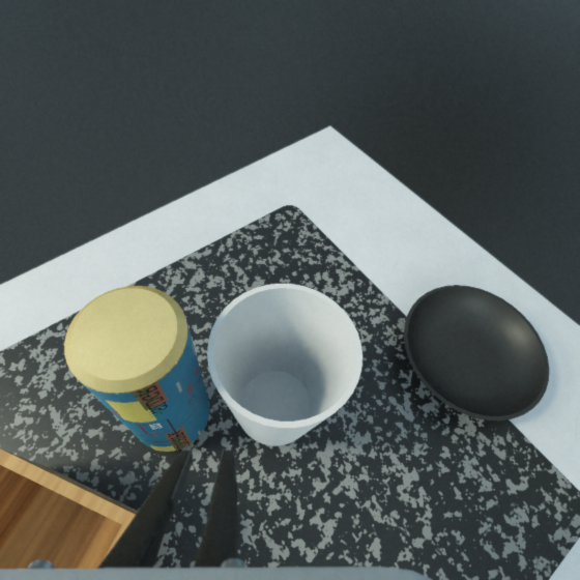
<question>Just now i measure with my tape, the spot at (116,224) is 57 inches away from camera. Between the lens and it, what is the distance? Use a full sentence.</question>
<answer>The spot at (116,224) sits 57 inches from the camera.</answer>
